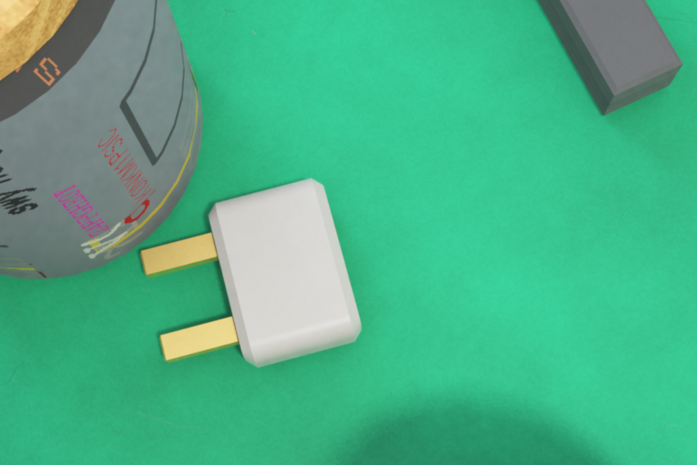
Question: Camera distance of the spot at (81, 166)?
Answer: 0.243 meters

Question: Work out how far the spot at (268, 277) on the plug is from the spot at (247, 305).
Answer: 0.008 meters

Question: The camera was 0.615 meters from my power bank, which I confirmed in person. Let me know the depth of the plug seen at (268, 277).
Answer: 0.29 meters

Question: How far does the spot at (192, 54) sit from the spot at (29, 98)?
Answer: 0.119 meters

